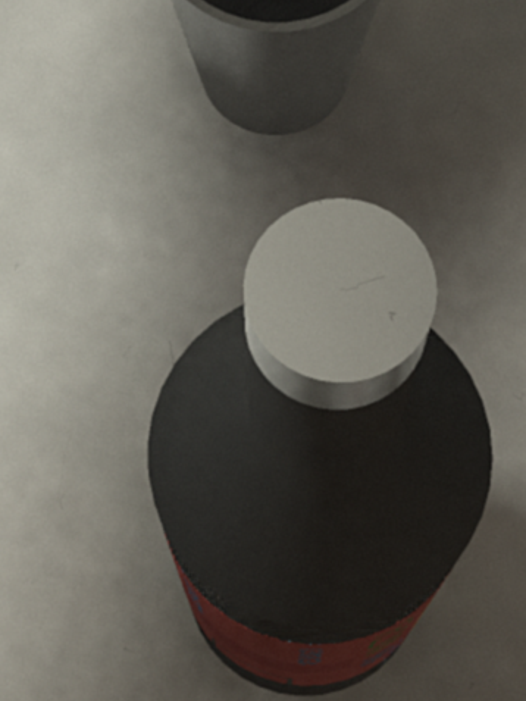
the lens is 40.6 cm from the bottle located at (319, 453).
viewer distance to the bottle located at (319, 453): 40.6 cm.
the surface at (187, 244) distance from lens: 77.8 cm.
